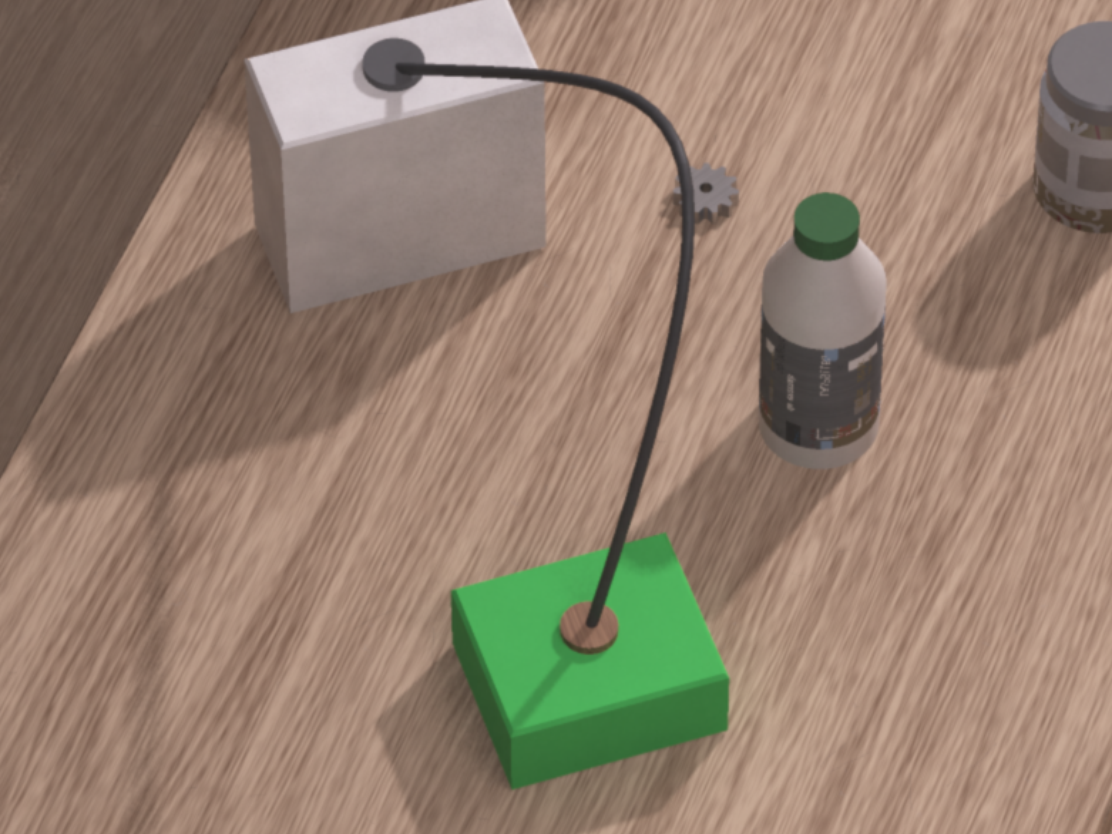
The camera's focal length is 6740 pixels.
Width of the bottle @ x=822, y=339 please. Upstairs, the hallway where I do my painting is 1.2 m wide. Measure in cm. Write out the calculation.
Depth ≈ 310.0 cm
Endpoints: (760, 328), (883, 333)
Size in pixels = √((883 - 760)² + (333 - 328)²) = 123 px
Actual size = depth × size in pixels / focal length = 310.0 × 123 / 6740 = 5.7 cm
